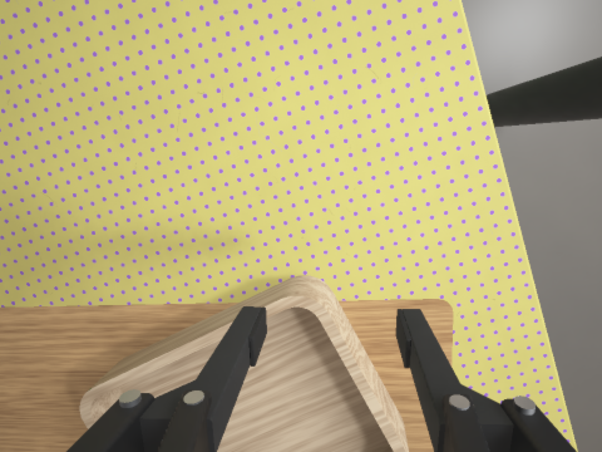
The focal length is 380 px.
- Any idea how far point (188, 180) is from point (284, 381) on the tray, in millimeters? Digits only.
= 161
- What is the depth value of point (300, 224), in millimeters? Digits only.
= 258
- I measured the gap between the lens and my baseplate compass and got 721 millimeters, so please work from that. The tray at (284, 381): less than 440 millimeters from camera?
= yes
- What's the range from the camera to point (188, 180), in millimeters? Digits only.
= 263
